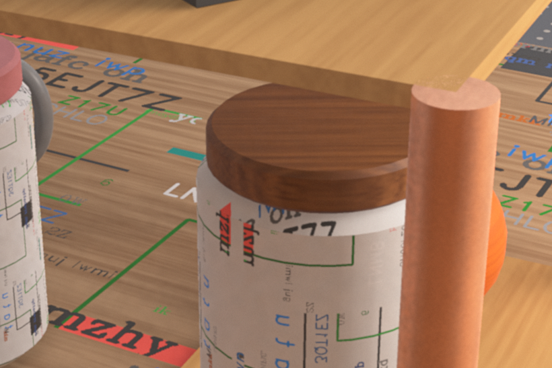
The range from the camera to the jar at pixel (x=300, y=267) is 43.3 cm.
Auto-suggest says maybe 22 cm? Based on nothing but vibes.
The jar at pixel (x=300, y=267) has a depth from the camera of 43.3 cm.
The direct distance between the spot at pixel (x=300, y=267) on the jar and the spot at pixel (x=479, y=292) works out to 12 cm.
